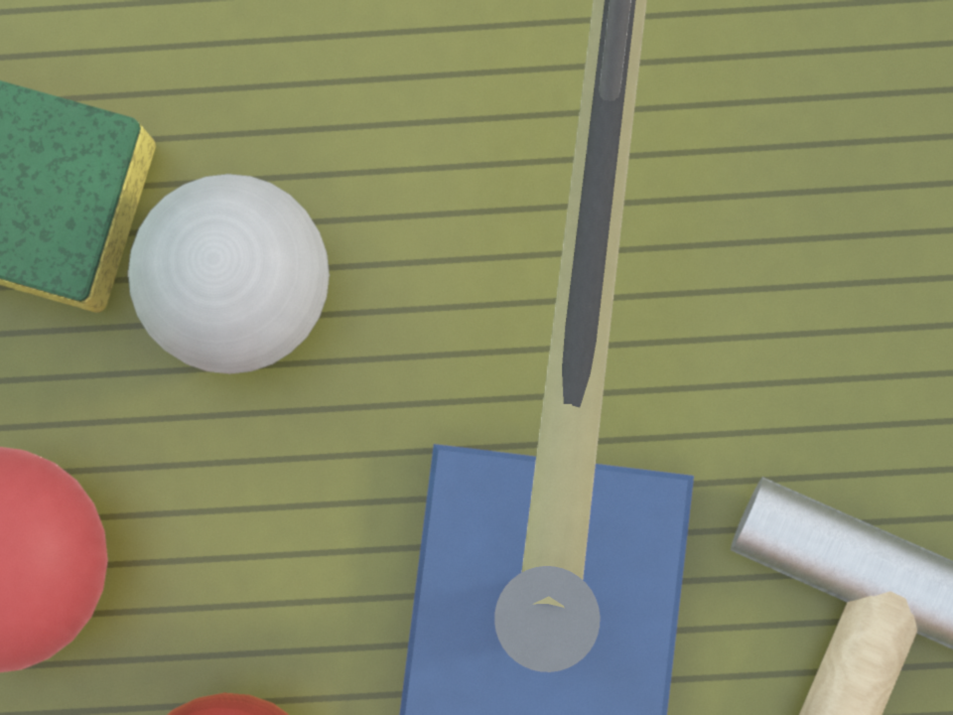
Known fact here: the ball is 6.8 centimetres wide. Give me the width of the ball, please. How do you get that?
Physical size ≈ 6.8 cm (given)
Answer: 6.8 cm
